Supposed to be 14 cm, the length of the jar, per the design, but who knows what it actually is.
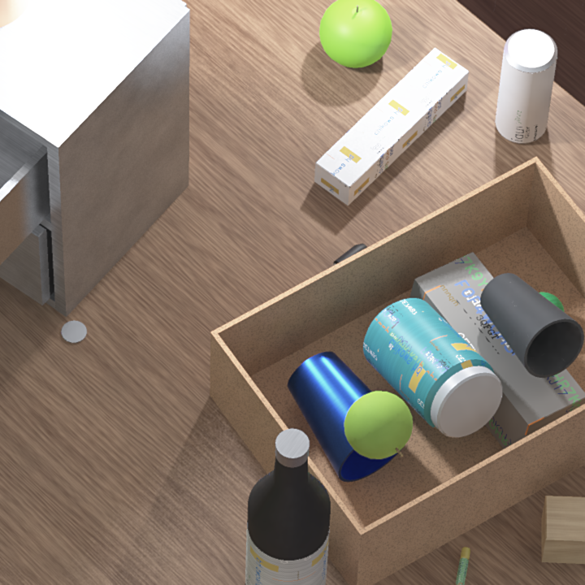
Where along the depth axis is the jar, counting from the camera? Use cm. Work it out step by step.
Real size ≈ 14.8 cm
Edge pixels: (379, 314), (487, 422)
Size in the image = √((487 - 379)² + (422 - 314)²) = 153 px
Focal length ≈ 3840 px
Depth = focal length × real size / size in the image = 3840 × 14.8 / 153 = 371.5 cm
